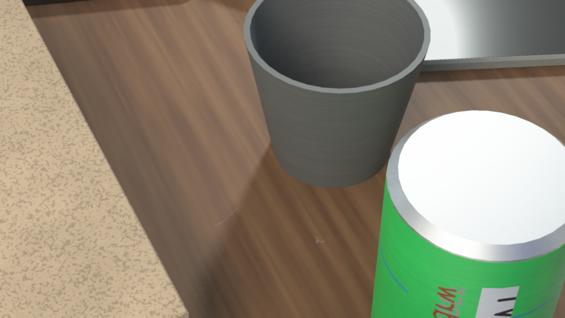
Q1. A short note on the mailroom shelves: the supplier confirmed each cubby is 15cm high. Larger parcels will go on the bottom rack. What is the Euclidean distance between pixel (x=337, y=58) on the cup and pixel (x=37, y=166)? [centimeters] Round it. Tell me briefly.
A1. Around 17cm, point to point.

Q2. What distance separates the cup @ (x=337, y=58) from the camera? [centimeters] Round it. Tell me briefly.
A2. Maybe 54cm.

